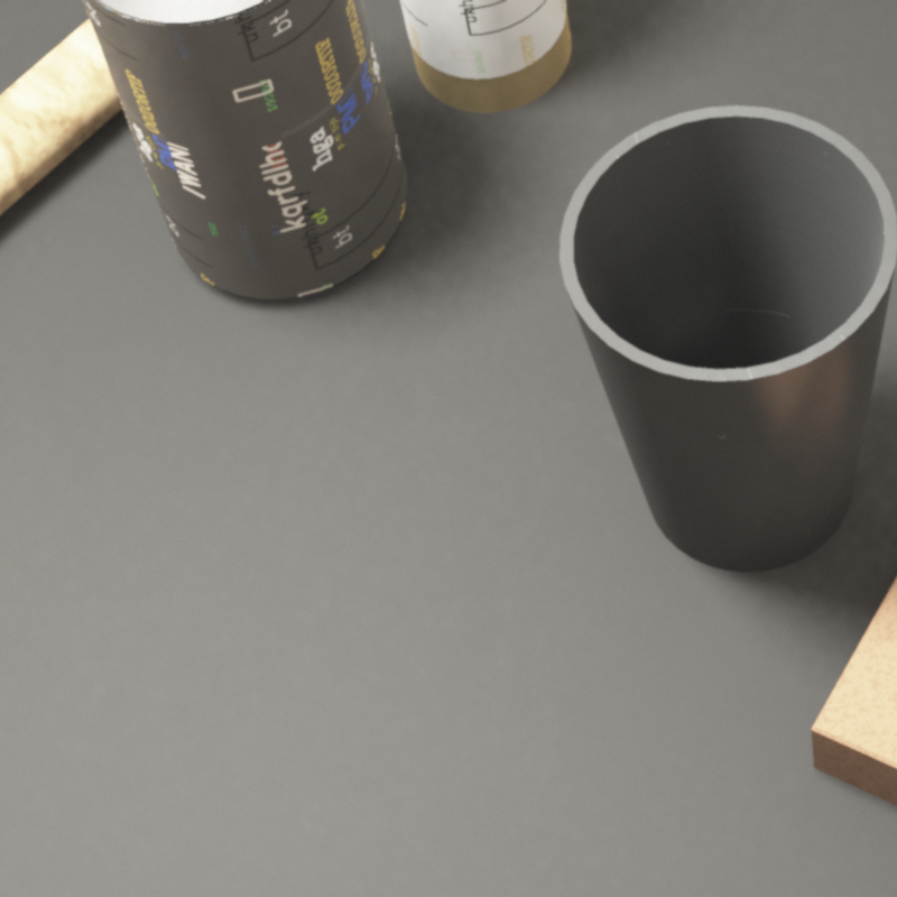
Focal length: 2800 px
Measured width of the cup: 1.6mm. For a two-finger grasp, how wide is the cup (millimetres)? That 1.6mm doesn't fit this picture. I'd estimate 70mm.
